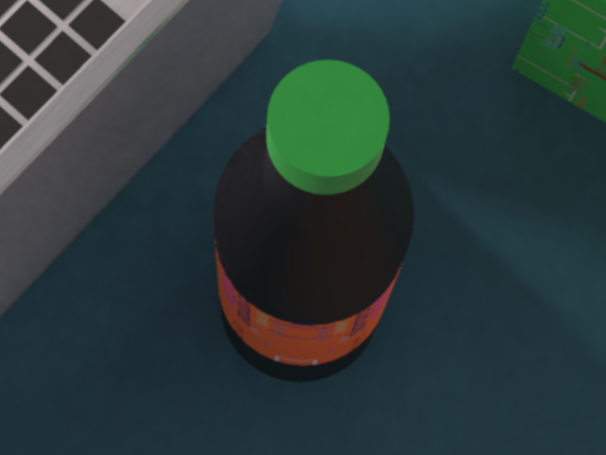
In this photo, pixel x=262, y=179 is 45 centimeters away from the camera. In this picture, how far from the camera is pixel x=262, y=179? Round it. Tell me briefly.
I'll go with the given 45 centimeters.
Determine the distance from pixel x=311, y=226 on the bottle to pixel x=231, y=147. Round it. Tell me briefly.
It comes to 19 centimeters.
